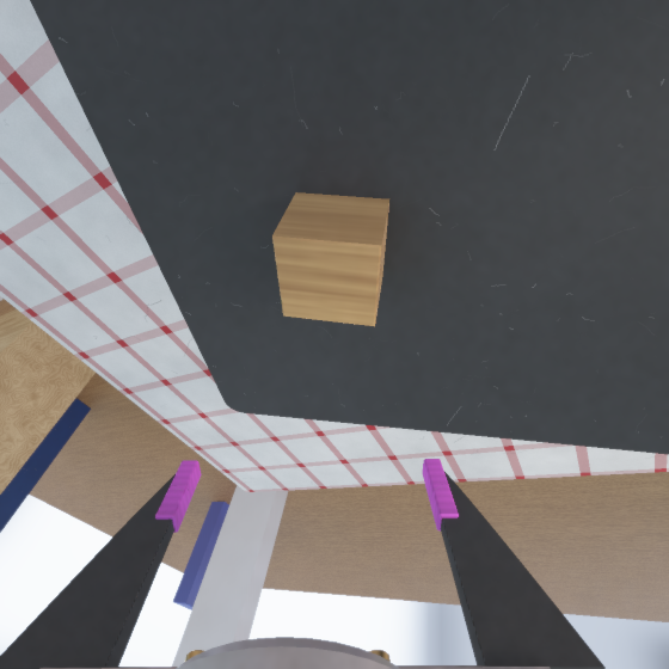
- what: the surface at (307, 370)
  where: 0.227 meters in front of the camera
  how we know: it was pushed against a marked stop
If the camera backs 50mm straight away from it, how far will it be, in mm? 277
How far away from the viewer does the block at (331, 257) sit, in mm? 130
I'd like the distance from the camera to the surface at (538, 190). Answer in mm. 136
